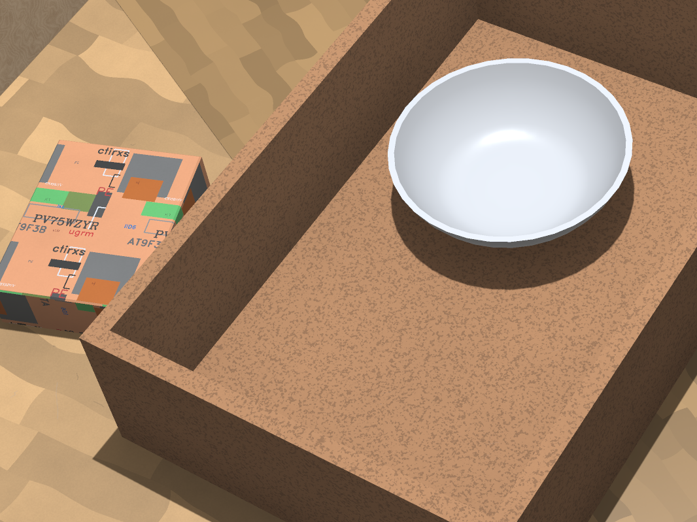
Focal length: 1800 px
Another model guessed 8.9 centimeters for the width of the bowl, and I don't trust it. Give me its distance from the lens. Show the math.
Actual size ≈ 11.2 cm
Opposite edges: (388, 153), (631, 153)
Size in the image = 631 − 388 = 243 px
Distance from the camera = focal length × actual size ÷ size in the image = 1800 × 11.2 ÷ 243 = 83.0 cm
